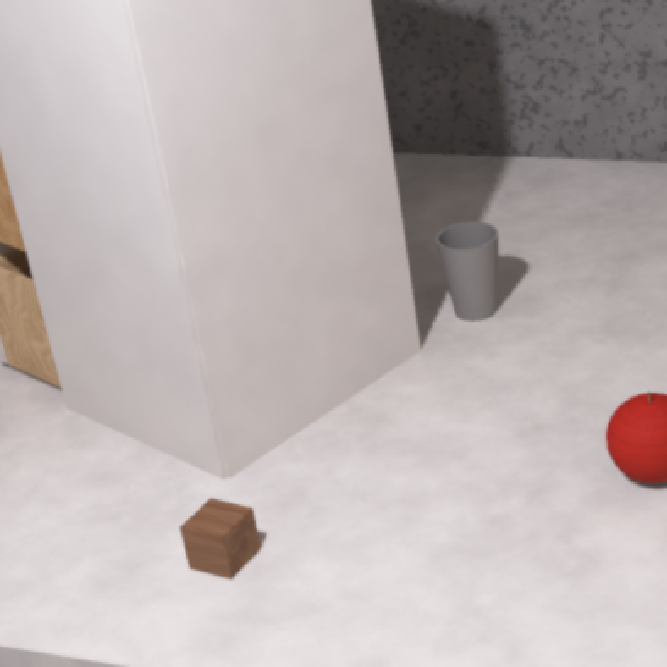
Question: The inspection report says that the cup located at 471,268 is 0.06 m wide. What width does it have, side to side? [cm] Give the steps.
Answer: Actual size = 6.0 cm (as stated)
Answer: 6.0 cm
